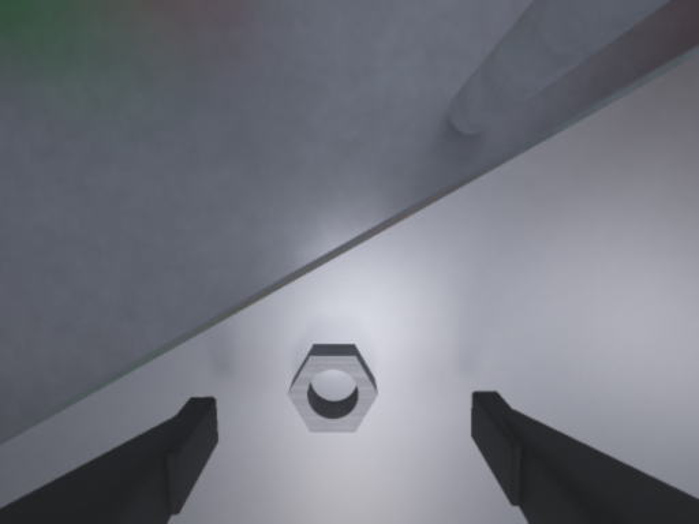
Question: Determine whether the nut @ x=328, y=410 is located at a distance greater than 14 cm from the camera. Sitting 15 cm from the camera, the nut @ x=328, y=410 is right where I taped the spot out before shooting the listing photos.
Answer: Yes

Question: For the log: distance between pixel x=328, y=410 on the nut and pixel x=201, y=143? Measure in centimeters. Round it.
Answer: ~83 cm

